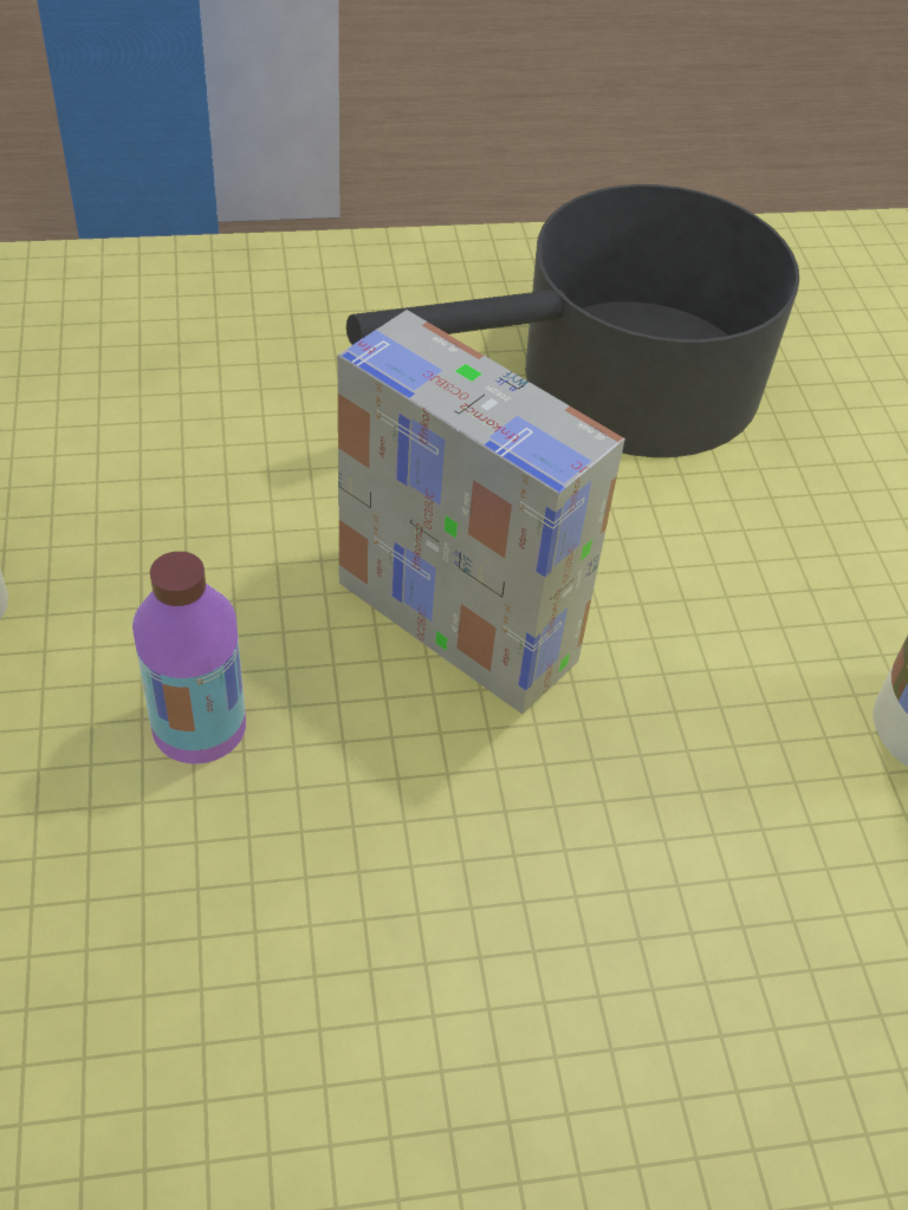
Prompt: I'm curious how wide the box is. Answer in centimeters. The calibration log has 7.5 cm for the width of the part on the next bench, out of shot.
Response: 18.4 cm wide.

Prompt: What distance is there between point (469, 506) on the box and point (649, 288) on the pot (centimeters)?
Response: It comes to 45.5 cm.

